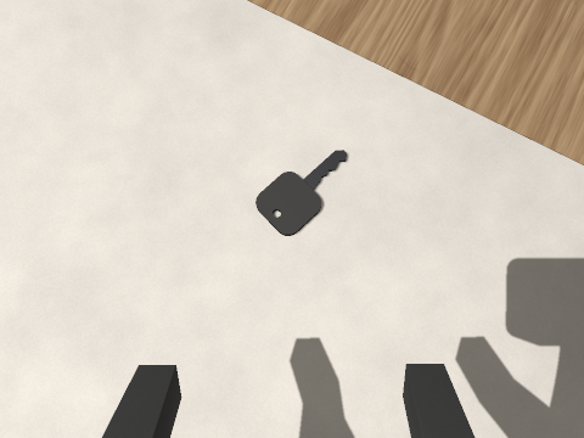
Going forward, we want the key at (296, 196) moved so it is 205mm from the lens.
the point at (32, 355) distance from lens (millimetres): 233
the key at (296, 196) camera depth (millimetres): 247
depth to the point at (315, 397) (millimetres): 227
